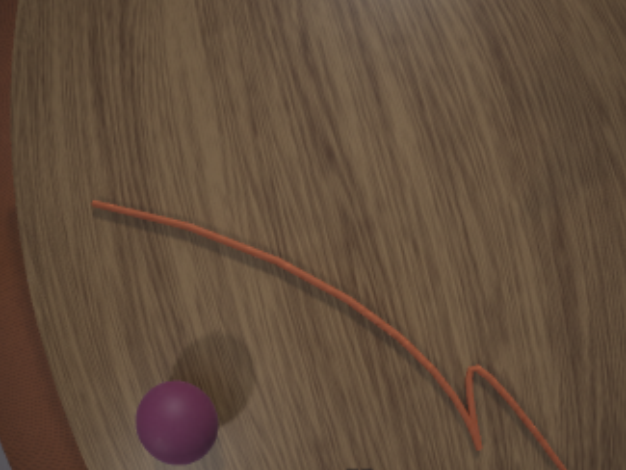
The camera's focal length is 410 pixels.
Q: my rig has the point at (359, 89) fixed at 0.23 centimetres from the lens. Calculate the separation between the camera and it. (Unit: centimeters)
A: Roughly 20.5 centimetres. The 0.23 centimetres figure must have the wrong number or unit.
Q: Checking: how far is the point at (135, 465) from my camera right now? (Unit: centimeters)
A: I'd say 20.2 centimetres.
